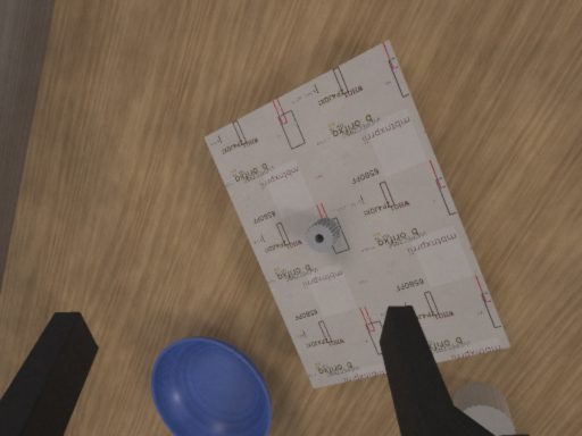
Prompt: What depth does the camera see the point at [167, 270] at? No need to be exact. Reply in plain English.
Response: About 41 centimetres.

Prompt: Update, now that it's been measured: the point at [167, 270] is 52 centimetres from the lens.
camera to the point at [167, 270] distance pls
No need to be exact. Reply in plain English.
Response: 52 centimetres.

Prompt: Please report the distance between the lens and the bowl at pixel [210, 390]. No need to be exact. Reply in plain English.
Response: Depth: 53 centimetres.

